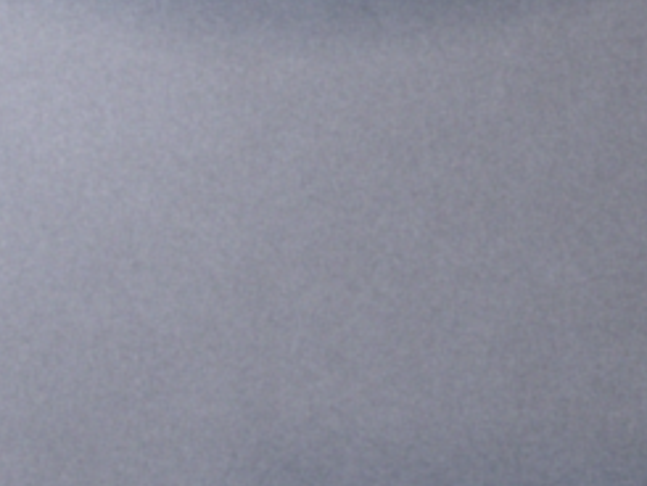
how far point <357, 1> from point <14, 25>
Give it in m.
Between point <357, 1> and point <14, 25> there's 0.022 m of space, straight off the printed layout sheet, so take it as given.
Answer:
No need to estimate: it's 0.022 m.
